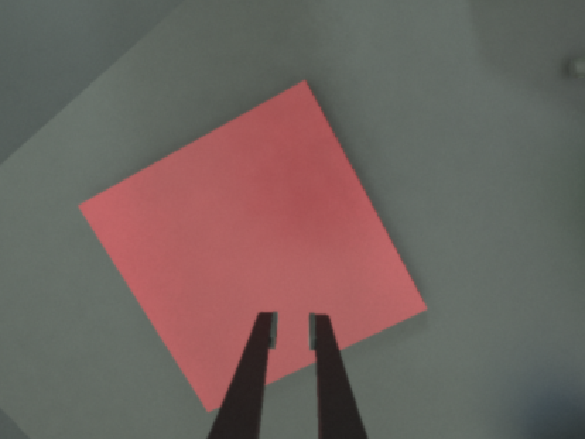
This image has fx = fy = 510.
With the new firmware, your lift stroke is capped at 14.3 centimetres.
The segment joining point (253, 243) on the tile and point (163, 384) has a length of 7.9 centimetres.
